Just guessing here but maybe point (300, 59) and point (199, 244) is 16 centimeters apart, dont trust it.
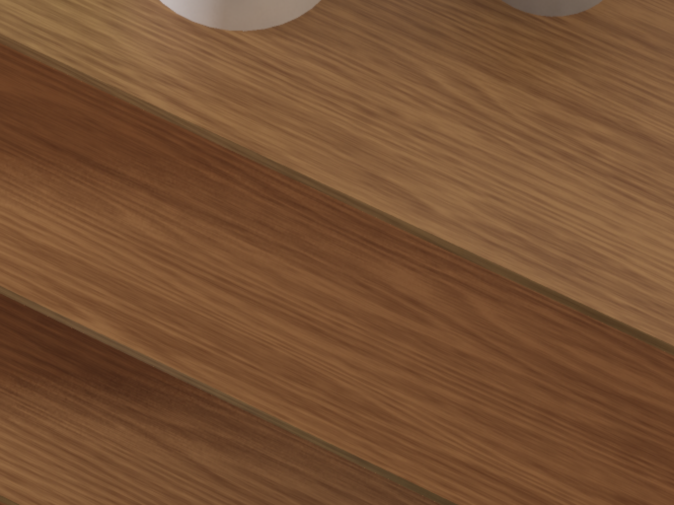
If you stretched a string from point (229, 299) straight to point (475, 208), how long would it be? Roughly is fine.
around 20 centimeters

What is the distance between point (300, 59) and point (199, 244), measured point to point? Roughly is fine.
around 18 centimeters

